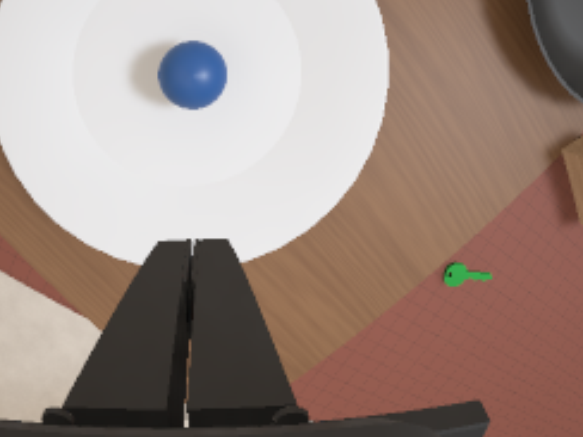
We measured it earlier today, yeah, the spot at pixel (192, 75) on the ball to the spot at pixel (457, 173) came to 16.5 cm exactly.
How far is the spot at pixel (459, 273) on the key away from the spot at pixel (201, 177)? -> about 17.2 cm
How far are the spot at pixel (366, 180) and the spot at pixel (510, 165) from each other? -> about 9.6 cm
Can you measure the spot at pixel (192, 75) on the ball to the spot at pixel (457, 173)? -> 16.5 cm
